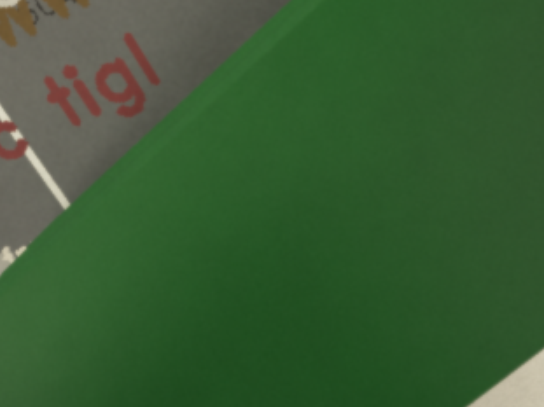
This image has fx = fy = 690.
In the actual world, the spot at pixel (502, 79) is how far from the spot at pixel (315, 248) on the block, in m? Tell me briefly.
0.017 metres or so.
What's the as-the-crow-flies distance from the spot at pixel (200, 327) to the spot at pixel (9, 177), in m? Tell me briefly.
Around 0.058 metres, point to point.
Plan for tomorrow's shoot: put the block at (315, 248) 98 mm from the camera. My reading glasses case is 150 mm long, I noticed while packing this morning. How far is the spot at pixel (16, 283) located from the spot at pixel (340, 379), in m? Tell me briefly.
Roughly 0.024 metres.
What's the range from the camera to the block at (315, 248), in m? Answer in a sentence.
I'd estimate 0.048 metres.
